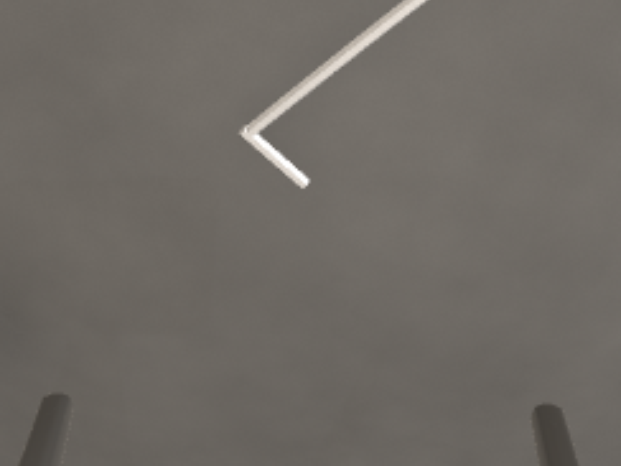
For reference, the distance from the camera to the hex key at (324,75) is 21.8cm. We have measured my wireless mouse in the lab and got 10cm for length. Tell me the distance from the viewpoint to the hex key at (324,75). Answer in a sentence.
In camera coordinates, the hex key at (324,75) has a depth of 21.8cm.
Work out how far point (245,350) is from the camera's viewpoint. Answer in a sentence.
Point (245,350) has a depth from the camera of 30.2cm.
